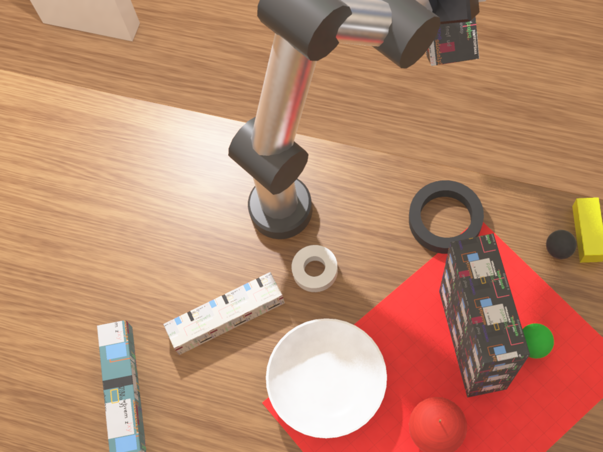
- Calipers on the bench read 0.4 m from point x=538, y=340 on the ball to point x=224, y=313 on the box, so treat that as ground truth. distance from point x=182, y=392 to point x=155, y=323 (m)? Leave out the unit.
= 0.1
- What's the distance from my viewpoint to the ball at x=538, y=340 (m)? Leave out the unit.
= 1.1
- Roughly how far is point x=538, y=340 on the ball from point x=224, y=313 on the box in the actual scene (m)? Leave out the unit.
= 0.4
